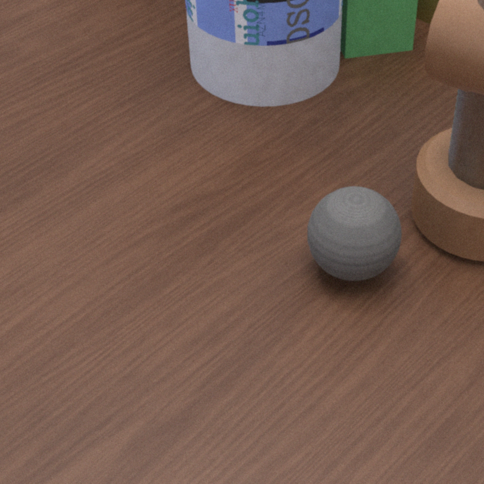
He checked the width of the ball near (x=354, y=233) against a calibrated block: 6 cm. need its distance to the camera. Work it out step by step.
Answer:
True span ≈ 6.0 cm (as stated)
Opposite edges: (307, 233), (401, 233)
Apparent span = 401 - 307 = 94 px
Focal length ≈ 960 px
Depth = focal length × true span / apparent span = 960 × 6.0 / 94 = 61.3 cm
